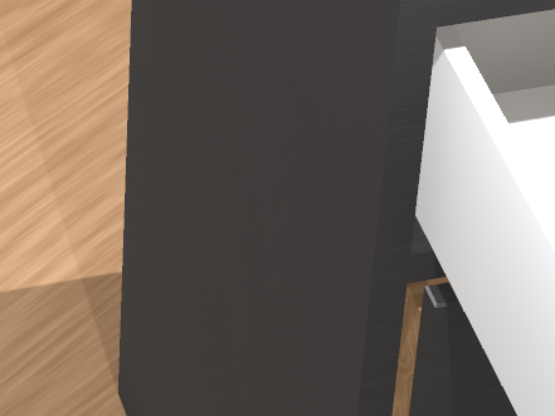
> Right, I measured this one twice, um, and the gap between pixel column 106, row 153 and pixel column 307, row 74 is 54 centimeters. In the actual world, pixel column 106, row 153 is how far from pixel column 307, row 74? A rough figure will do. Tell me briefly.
54 centimeters, going by the figure you gave.
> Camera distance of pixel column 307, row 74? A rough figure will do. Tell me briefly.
That's 113 centimeters.
